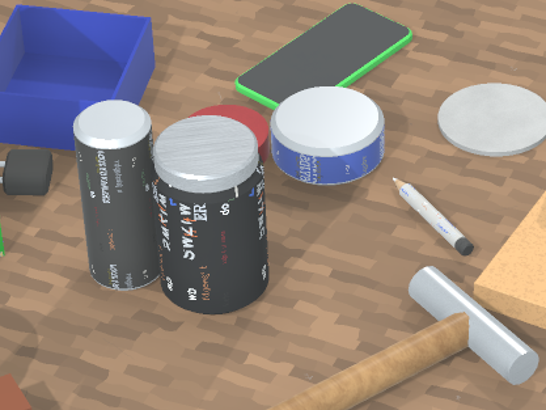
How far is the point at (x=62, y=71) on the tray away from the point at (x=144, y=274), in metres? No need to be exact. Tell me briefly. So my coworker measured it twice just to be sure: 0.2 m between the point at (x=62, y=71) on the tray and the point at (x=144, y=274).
I'll go with the given 0.2 m.
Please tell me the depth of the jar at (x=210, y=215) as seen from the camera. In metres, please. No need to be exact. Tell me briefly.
That's 1.2 m.
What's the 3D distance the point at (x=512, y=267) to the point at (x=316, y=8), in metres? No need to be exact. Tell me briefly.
I get 0.3 m.
